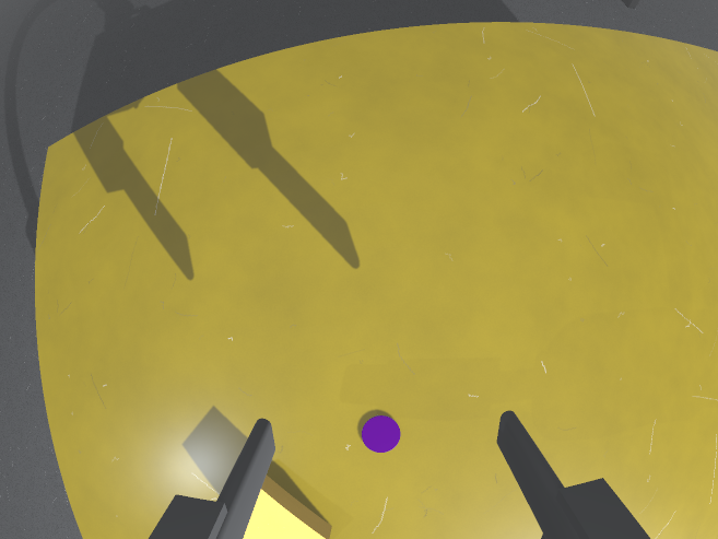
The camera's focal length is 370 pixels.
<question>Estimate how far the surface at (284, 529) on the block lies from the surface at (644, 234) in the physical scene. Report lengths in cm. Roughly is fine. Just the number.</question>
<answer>32</answer>
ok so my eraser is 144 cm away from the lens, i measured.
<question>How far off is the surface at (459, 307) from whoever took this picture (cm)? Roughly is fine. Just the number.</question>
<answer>21</answer>
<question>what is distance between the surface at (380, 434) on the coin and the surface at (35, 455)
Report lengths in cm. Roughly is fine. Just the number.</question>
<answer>124</answer>
